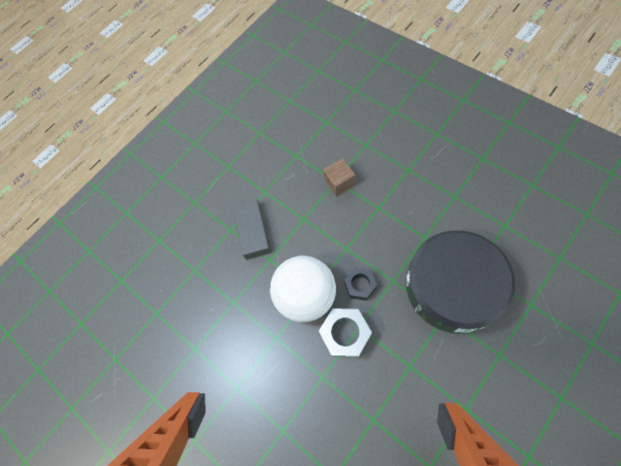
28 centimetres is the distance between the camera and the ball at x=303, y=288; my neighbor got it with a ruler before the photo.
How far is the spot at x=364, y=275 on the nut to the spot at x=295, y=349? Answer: About 8 centimetres.
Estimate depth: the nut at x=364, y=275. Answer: About 32 centimetres.
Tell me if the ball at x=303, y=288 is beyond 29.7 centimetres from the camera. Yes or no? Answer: No.
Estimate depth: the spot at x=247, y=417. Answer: About 29.8 centimetres.
